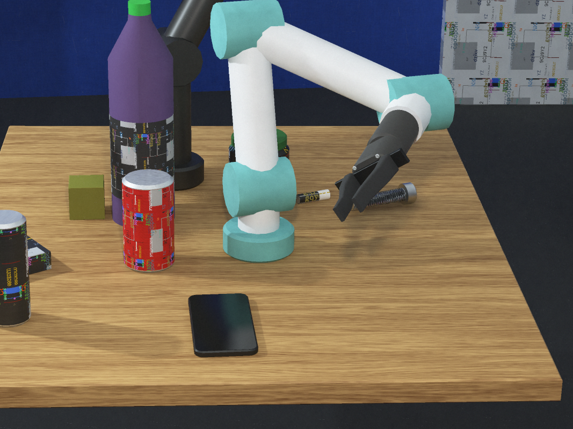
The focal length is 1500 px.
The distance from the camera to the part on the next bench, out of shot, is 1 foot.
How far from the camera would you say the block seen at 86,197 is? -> About 6.9 feet.
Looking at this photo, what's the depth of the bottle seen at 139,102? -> It's about 6.6 feet away.
